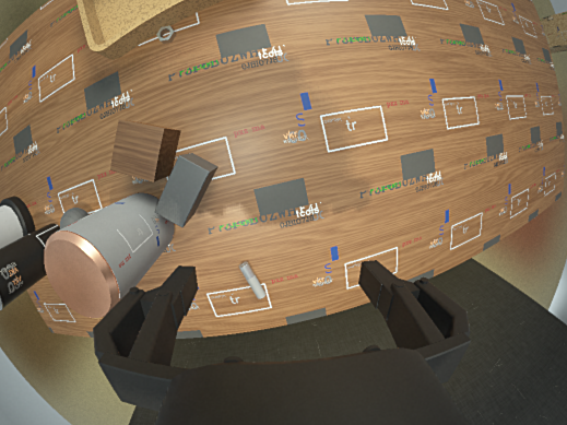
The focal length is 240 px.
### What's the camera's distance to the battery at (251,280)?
Close to 241 millimetres.

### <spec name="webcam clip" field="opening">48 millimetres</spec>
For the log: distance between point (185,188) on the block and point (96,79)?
Looks like 169 millimetres.

